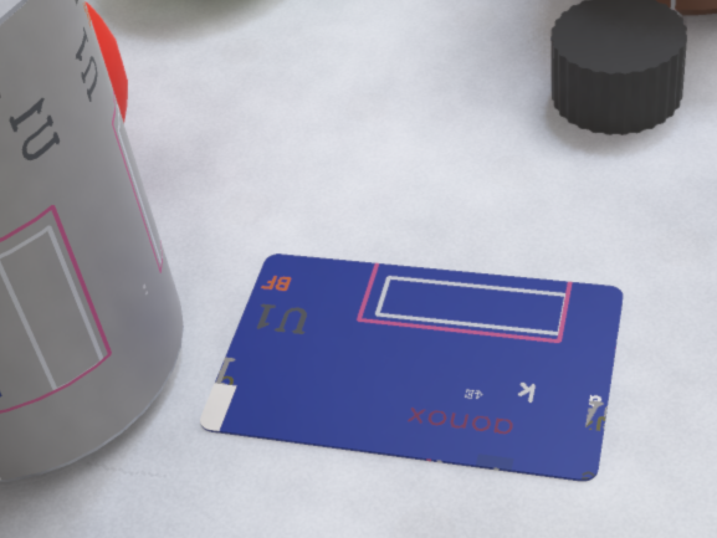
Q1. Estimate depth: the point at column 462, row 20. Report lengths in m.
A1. ~0.374 m

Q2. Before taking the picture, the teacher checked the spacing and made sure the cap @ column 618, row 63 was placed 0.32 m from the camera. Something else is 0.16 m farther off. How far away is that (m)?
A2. 0.48 m

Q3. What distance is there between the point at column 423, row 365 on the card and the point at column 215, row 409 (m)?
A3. ~0.047 m

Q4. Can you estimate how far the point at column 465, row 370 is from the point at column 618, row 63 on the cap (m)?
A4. ~0.092 m

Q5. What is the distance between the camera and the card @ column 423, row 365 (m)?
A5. ~0.284 m

